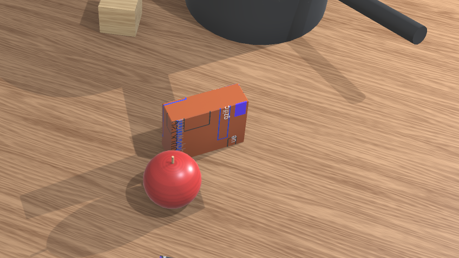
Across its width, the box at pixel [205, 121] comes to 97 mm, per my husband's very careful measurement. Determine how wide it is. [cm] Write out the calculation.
Actual span ≈ 9.7 cm (as stated)
Answer: 9.7 cm
